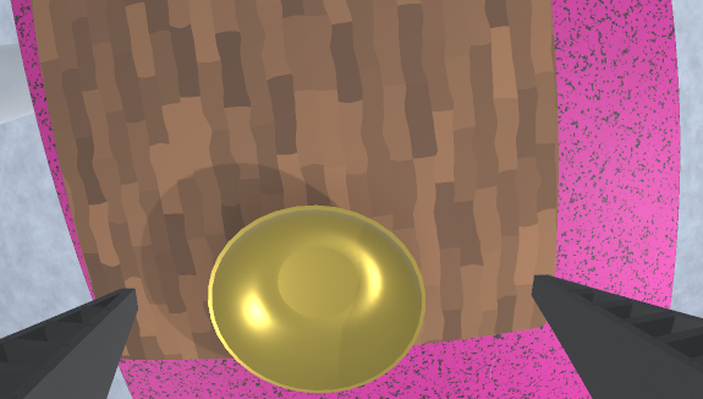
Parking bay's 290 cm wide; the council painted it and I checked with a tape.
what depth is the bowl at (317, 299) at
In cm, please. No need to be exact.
The bowl at (317, 299) sits about 43 cm away.
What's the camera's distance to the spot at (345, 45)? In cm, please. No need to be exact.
Approximately 37 cm.
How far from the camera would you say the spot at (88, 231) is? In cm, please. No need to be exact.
Looks like 42 cm.
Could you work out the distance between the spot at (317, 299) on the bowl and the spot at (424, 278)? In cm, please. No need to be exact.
My estimate is 9 cm.
